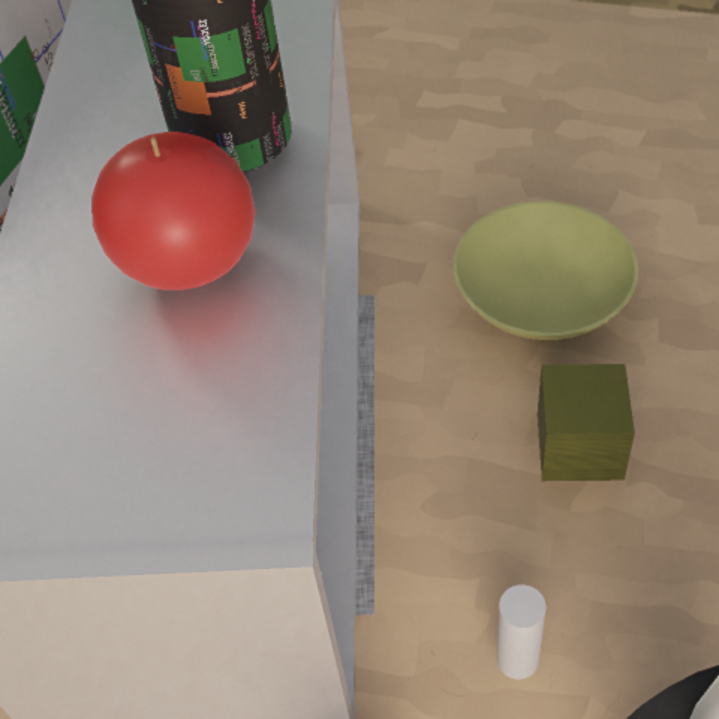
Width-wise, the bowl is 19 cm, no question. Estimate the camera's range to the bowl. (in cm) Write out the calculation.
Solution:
True span ≈ 19.0 cm (from the question)
Edge pixels: (454, 270), (637, 270)
Apparent span = 637 − 454 = 183 px
Focal length ≈ 1060 px
Depth = focal length × true span ÷ apparent span = 1060 × 19.0 ÷ 183 = 110.1 cm
